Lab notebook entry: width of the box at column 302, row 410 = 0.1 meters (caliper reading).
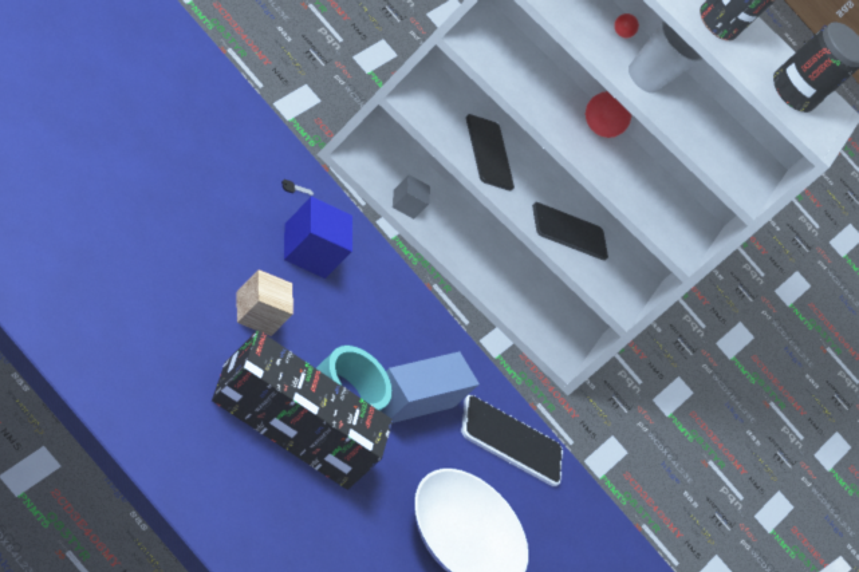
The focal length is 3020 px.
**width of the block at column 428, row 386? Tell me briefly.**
Measured across, the block at column 428, row 386 comes to 0.07 meters.

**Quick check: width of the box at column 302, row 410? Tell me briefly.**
The span of the box at column 302, row 410 from edge to edge is 0.1 meters.

